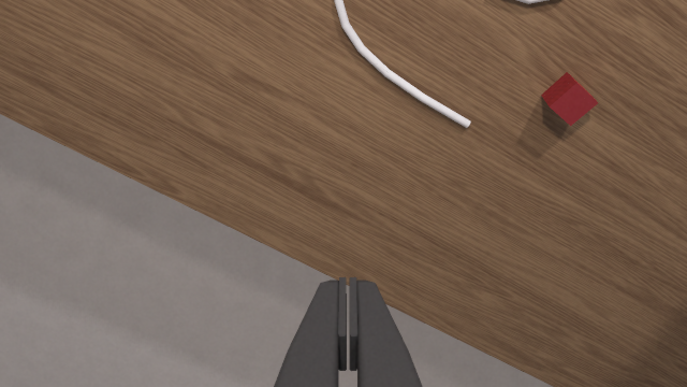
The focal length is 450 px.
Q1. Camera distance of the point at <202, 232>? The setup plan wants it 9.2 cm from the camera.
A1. Depth: 135.6 cm.

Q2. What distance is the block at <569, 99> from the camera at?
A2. The camera is 34.8 cm from the block at <569, 99>.

